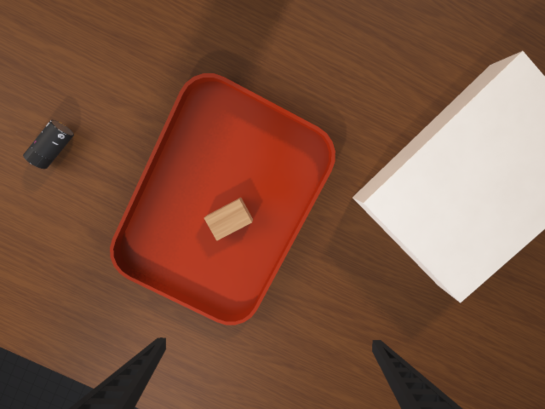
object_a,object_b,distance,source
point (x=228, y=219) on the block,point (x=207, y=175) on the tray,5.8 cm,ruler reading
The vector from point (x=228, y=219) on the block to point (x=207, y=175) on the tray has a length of 5.8 cm.
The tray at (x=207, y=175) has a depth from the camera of 38.2 cm.
